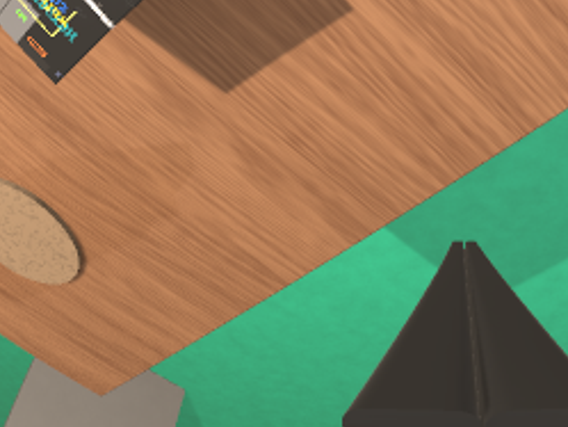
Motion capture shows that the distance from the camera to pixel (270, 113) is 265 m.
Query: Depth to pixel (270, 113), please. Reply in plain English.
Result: Roughly 265 millimeters. The 265 m figure must have the wrong number or unit.
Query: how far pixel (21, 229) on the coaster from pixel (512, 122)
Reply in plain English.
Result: I'd say 307 millimeters.
